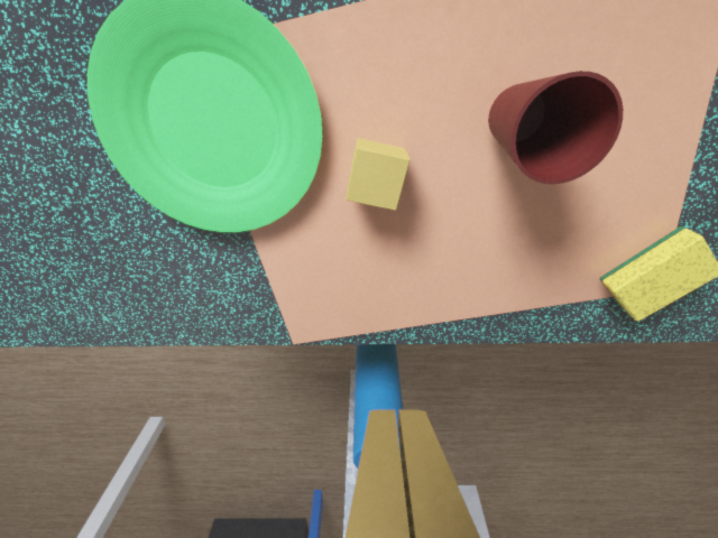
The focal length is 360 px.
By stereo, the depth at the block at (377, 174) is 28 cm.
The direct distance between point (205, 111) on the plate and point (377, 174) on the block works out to 15.2 cm.
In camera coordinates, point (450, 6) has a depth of 26.1 cm.
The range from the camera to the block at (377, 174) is 28 cm.
